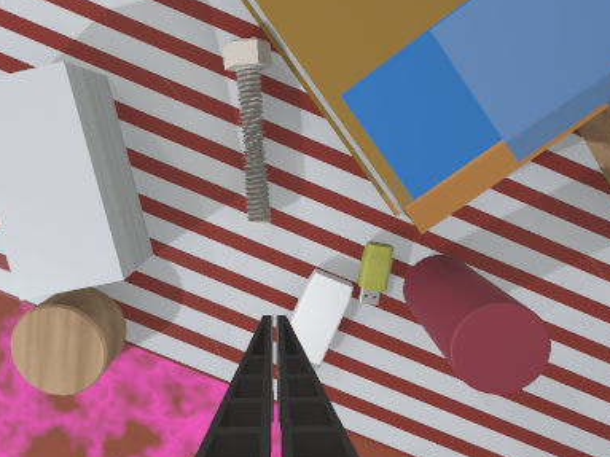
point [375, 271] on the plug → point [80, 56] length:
6 inches
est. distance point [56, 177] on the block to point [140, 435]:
5 inches
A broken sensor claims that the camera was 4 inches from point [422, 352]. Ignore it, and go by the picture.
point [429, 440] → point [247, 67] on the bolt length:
7 inches
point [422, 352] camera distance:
7 inches
